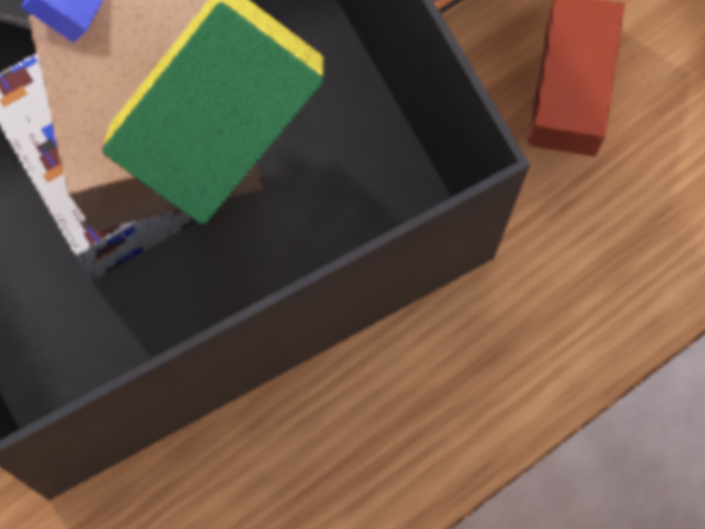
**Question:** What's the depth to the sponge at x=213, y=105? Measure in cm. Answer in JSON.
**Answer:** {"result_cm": 99.5}

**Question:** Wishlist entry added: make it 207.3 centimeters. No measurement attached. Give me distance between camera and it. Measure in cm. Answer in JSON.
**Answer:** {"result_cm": 99.5}

